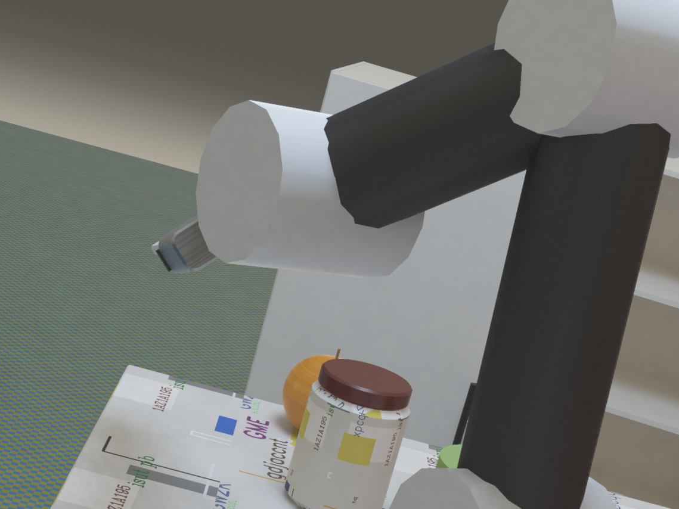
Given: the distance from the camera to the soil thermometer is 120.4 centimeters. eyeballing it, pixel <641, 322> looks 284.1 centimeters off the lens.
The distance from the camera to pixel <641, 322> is 244.5 centimeters.
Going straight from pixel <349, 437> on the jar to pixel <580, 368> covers 42.7 centimeters.
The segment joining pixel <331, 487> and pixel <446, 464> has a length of 11.5 centimeters.
